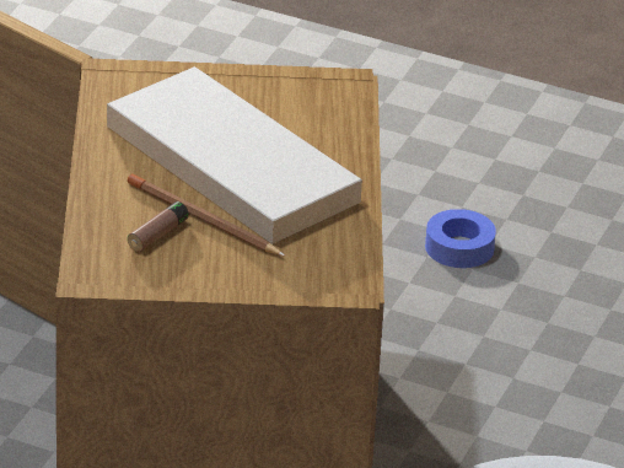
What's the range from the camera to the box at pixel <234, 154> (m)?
Around 2.22 m.
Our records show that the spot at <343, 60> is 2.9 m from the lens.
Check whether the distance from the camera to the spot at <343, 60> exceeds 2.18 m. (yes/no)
Yes.
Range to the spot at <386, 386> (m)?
Around 2.51 m.
